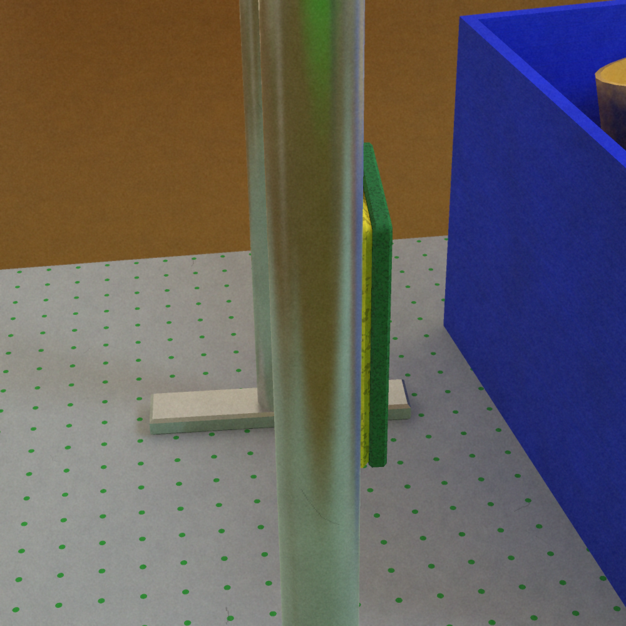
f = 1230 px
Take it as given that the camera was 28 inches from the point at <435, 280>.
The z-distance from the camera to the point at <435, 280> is 28 inches.
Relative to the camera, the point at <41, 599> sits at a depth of 20 inches.
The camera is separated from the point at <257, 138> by 20 inches.
